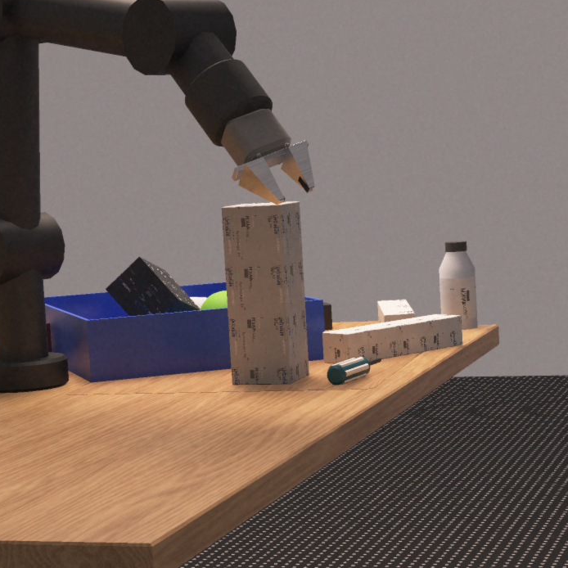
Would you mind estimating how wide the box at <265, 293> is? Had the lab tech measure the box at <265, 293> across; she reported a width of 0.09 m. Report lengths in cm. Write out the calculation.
Real size = 9.0 cm (given)
No estimate is needed, so the answer is 9.0 cm.
